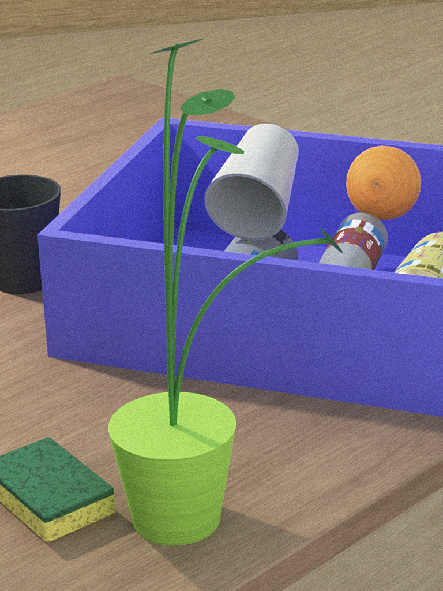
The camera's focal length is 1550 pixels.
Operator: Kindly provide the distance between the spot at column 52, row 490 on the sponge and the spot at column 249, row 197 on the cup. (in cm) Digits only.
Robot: 42
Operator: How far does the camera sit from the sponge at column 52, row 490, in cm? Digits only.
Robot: 115.4
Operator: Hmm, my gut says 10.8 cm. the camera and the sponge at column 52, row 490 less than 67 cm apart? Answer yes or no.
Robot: No
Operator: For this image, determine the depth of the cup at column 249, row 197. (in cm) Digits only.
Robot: 146.5
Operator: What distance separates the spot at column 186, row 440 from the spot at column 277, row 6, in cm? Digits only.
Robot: 373.7
